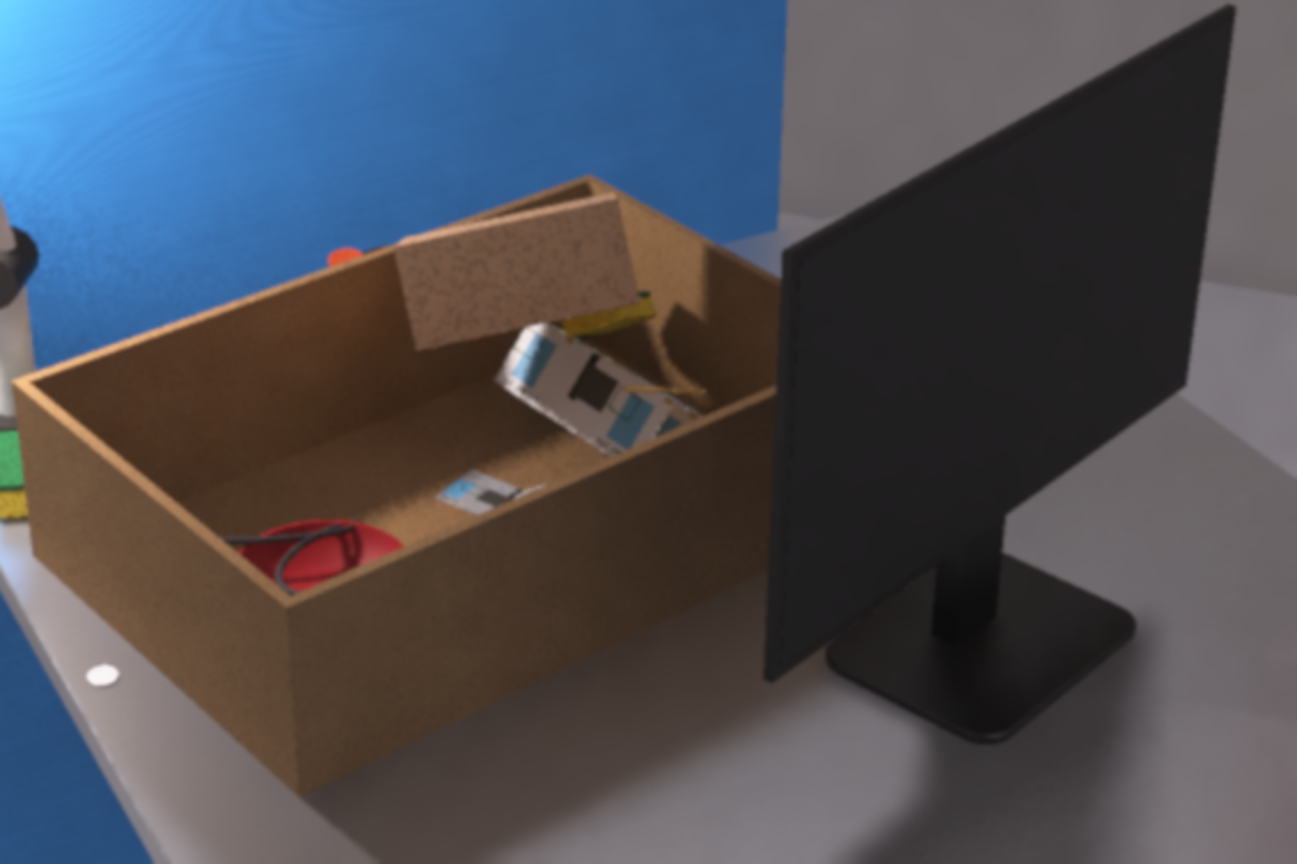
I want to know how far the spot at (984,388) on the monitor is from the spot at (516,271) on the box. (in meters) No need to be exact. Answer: Around 0.4 m
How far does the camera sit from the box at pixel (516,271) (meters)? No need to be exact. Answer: Around 2.2 m
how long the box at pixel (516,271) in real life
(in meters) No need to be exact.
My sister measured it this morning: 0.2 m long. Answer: 0.2 m
